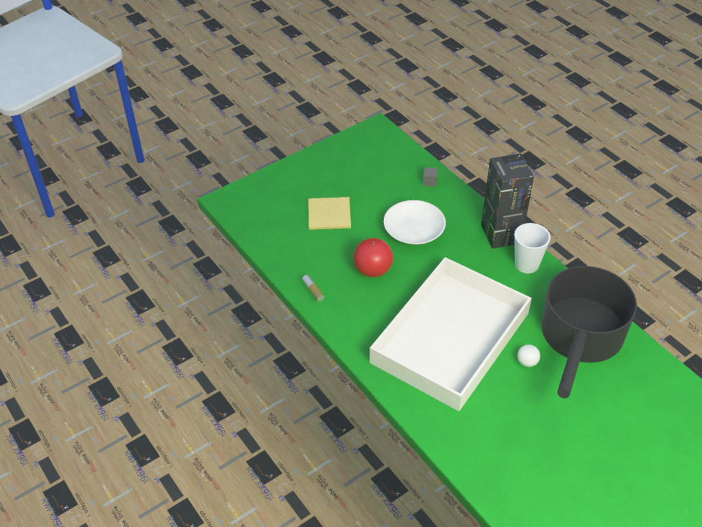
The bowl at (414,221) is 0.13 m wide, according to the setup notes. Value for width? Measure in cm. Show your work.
Real span = 13.0 cm (from the question)
Answer: 13.0 cm
